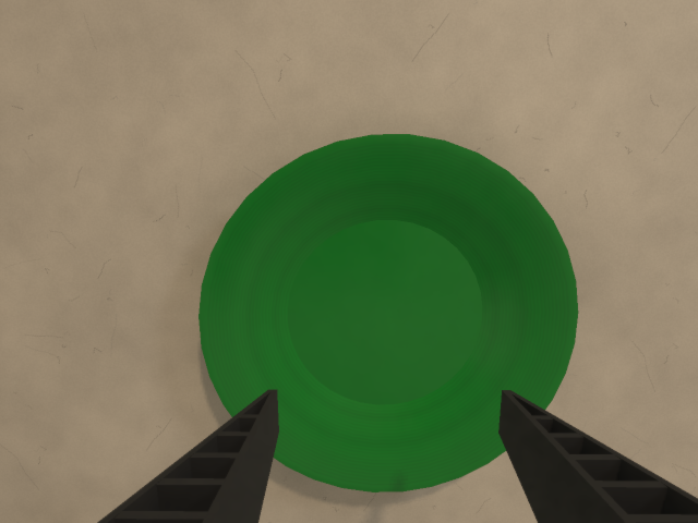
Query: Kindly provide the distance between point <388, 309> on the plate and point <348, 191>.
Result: Straight line: 5.7 cm.
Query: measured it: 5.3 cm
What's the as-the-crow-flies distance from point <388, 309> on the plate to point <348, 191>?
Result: I'll go with the given 5.3 cm.
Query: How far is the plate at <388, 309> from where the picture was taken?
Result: Depth: 17.8 cm.
